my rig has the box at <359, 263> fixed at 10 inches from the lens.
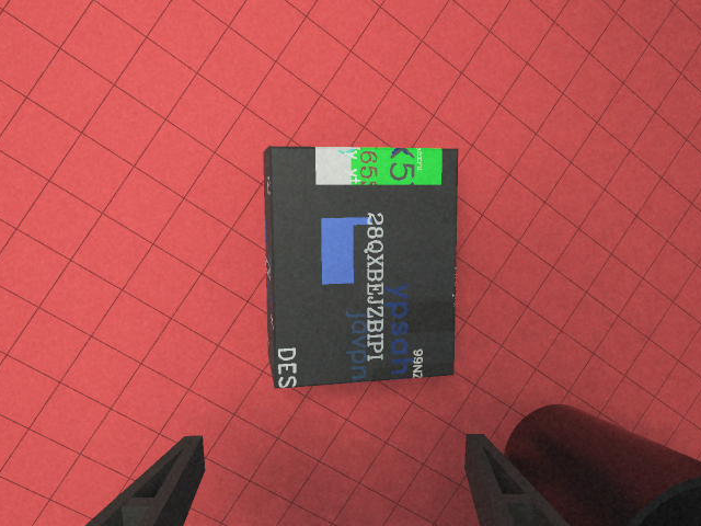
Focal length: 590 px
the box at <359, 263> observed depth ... 10 inches.
